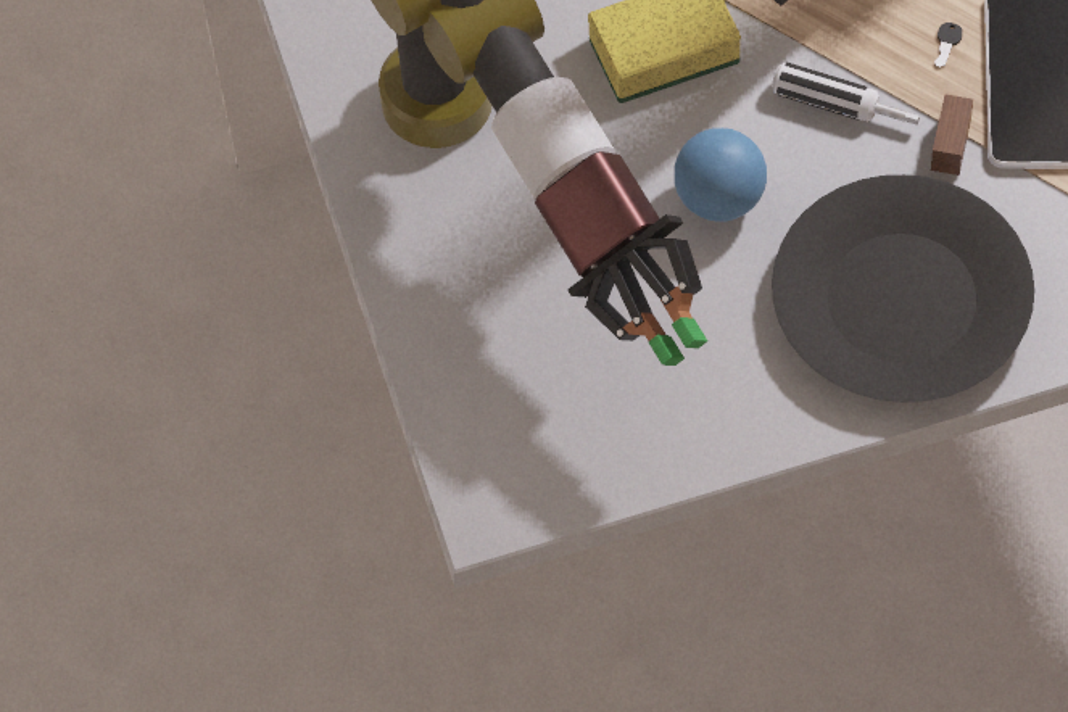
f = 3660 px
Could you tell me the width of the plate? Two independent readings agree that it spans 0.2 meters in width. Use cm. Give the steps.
Physical size = 20.0 cm, as given
So the width is 20.0 cm.
